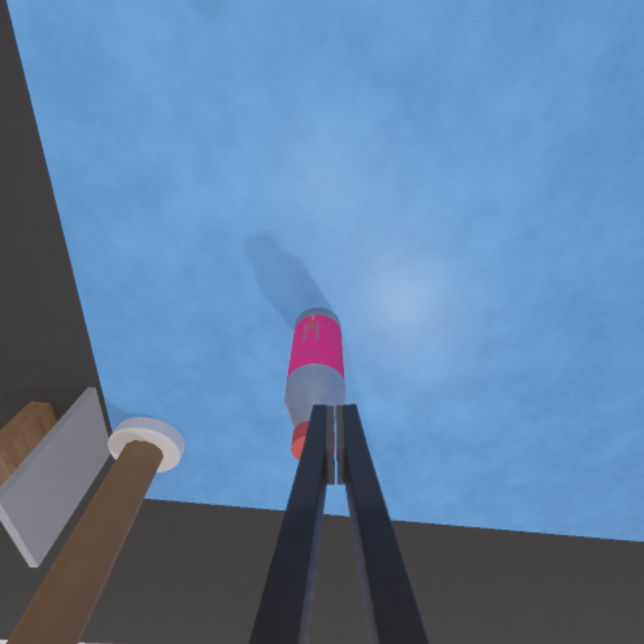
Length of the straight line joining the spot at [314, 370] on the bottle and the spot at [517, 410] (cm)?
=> 31.1
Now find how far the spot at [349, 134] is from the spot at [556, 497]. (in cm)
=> 60.7
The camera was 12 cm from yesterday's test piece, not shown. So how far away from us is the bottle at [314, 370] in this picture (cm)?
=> 26
